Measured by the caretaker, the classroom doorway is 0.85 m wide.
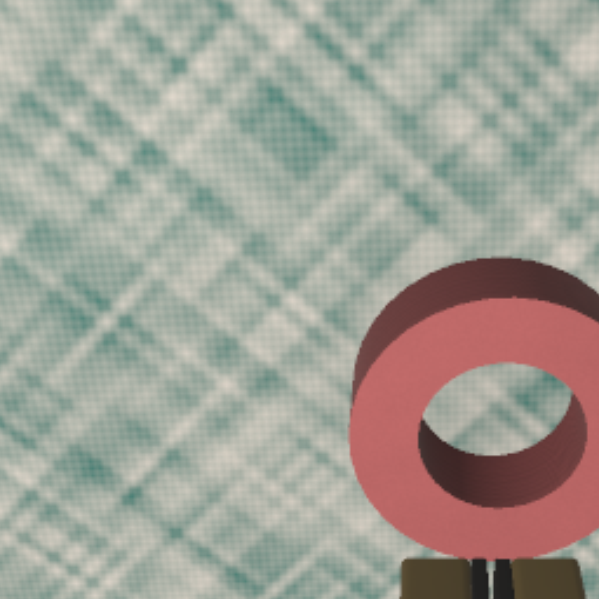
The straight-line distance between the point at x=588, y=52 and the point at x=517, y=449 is 0.08 m.
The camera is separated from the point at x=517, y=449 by 0.22 m.
